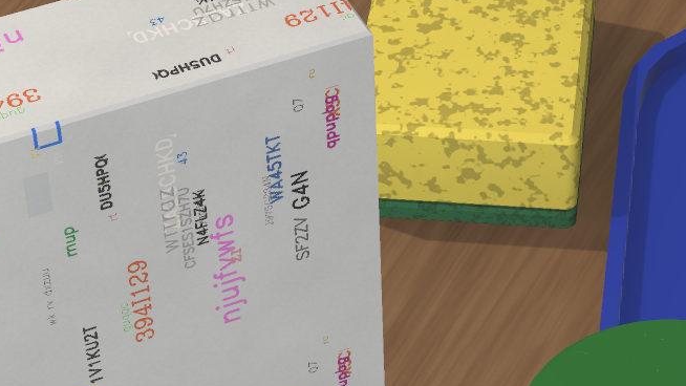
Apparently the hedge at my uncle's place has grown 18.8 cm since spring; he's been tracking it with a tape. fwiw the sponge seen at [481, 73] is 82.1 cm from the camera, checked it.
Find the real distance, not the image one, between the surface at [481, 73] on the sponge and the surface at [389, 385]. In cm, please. 11.3 cm
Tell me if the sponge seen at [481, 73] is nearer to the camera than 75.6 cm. no
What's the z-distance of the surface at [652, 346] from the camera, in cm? 55.2 cm
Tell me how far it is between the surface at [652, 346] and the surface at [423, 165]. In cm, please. 26.4 cm
